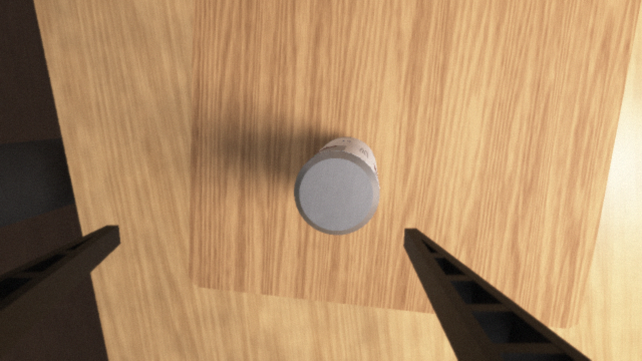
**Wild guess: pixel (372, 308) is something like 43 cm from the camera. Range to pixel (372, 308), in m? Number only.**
0.416

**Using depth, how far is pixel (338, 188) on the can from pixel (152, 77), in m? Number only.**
0.238

